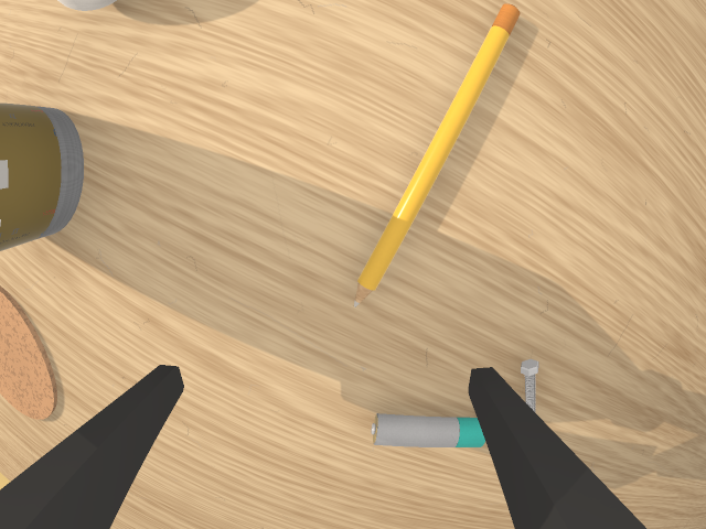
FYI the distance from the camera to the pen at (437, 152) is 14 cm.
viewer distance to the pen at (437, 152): 14 cm
